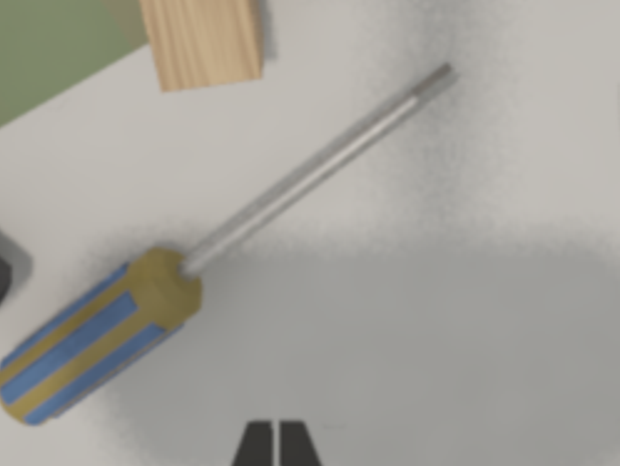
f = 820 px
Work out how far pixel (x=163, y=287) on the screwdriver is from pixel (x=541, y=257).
The distance is about 97 millimeters.
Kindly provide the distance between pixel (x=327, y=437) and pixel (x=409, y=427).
About 24 millimeters.
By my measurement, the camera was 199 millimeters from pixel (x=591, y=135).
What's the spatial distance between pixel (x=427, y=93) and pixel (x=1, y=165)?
Straight line: 104 millimeters.
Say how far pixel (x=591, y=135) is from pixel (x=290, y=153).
72 millimeters
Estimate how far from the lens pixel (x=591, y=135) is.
199 millimeters from the camera.
